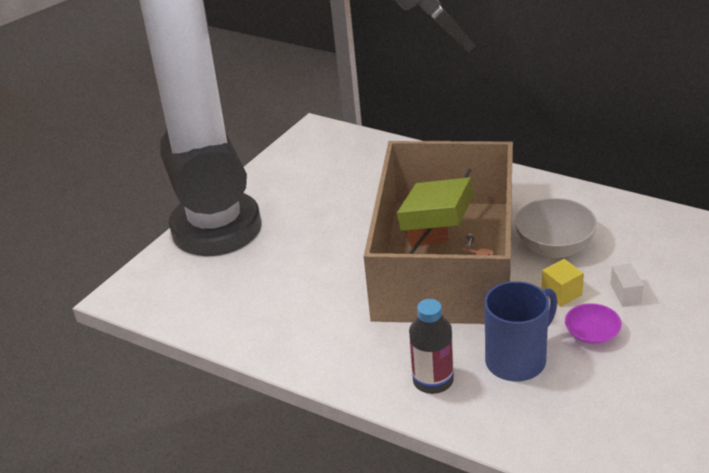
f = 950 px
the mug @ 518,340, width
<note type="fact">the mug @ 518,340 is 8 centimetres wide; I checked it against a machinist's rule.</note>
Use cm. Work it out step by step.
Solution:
Real size = 8.0 cm (your figure)
There's nothing to calculate: the width is 8.0 cm.
